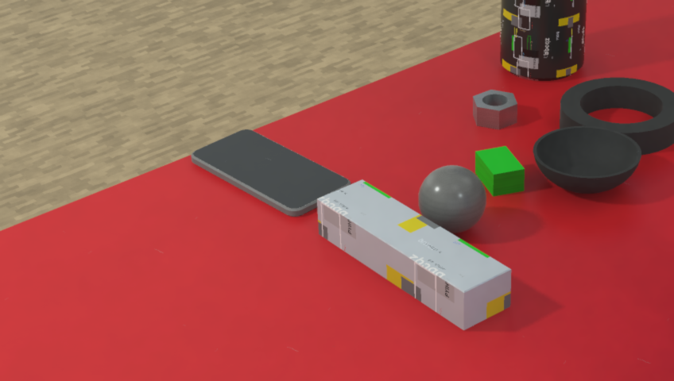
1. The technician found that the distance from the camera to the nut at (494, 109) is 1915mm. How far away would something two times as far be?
That would be 3830mm.
